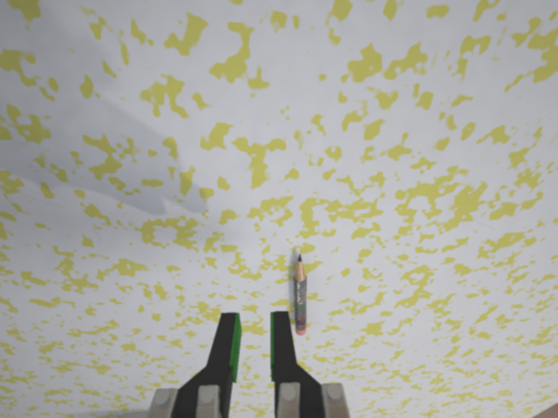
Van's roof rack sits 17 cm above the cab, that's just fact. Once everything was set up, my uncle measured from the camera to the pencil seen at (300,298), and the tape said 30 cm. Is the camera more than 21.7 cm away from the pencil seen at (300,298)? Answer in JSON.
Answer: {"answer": true}
